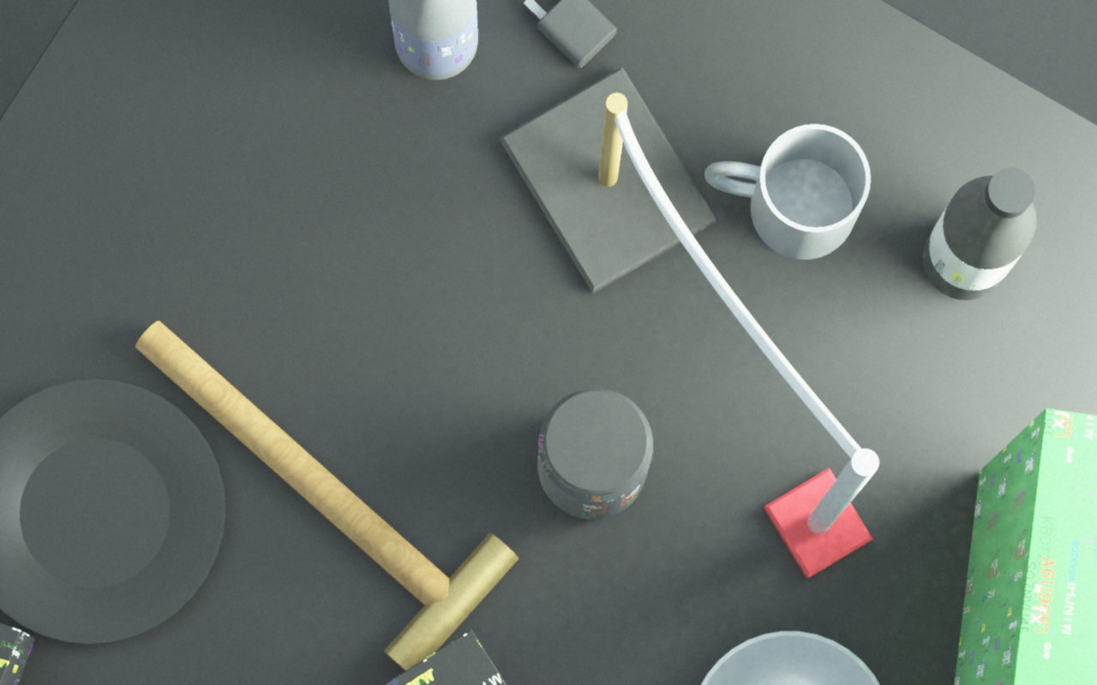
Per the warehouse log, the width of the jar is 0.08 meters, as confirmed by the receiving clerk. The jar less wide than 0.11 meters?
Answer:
yes
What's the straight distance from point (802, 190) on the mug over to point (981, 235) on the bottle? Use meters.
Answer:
0.22 meters
